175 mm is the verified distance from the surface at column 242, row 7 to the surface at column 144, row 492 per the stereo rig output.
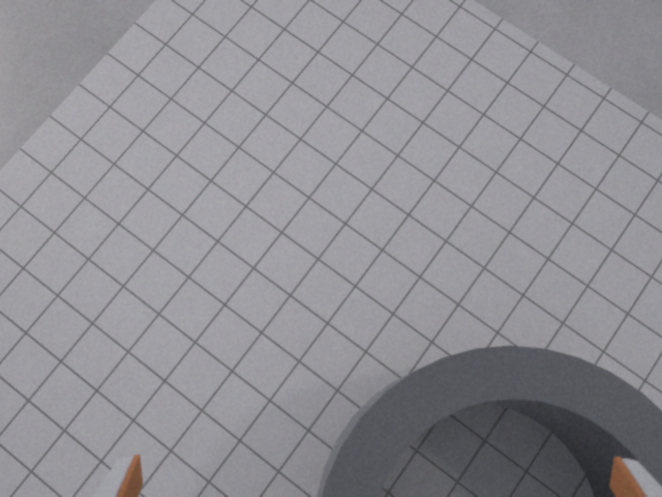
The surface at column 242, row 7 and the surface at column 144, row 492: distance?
175 mm
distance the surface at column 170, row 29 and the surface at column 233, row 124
approximately 46 mm
